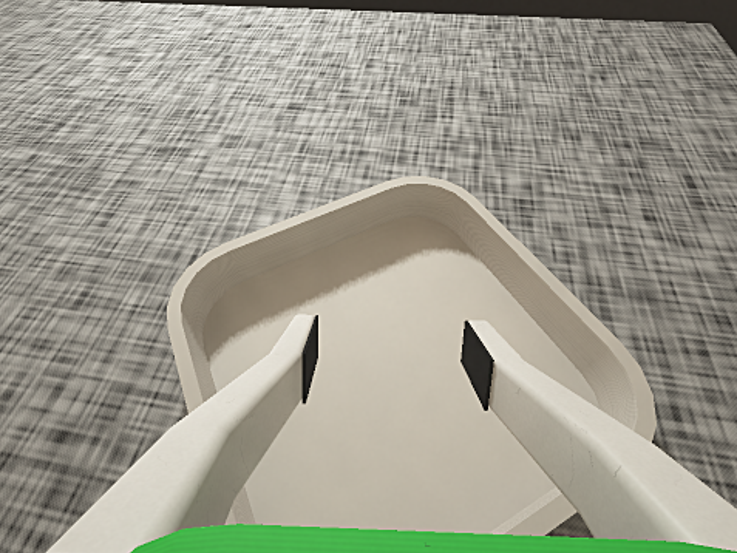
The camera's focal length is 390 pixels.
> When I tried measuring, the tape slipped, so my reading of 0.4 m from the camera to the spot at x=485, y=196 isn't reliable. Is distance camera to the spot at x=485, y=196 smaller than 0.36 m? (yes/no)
Yes
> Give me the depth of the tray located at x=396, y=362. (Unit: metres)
0.223 m
